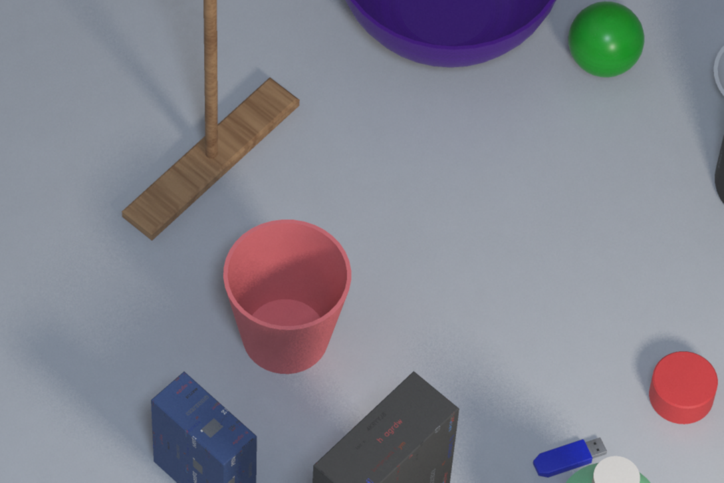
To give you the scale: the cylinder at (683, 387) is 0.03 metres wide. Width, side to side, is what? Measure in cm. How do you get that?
Real size = 3.0 cm (from the question)
Answer: 3.0 cm
